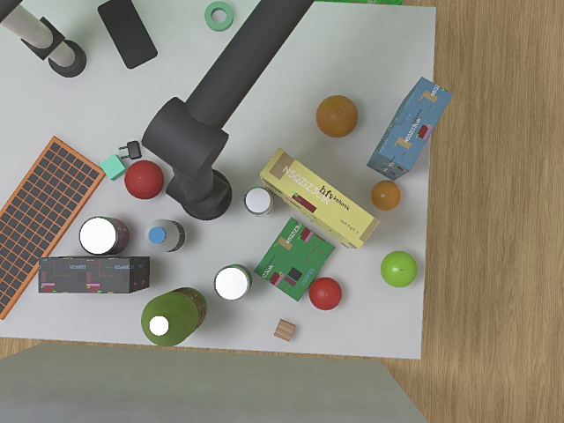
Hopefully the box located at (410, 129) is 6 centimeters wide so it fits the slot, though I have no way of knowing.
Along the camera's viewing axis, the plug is 152 centimeters out.
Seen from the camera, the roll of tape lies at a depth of 153 centimeters.
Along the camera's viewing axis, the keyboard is 151 centimeters out.
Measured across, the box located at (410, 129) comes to 7 centimeters.
